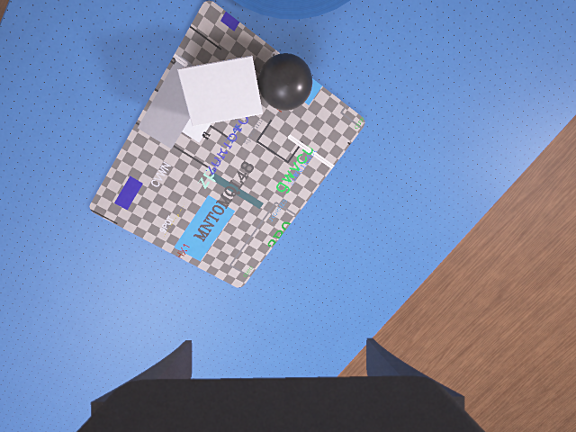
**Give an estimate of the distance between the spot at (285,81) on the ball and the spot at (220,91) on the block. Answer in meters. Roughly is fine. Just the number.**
0.06

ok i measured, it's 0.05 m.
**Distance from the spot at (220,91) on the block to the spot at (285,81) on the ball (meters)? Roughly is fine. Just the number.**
0.05

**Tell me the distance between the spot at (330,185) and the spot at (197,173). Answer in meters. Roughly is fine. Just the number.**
0.13

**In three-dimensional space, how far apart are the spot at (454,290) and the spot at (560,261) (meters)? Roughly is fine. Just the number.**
0.31

